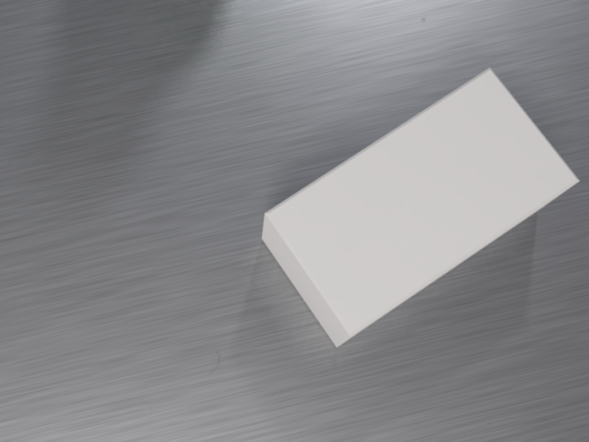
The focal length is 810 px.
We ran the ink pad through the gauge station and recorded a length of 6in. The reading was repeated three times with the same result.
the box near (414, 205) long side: 3in
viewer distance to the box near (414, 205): 8in
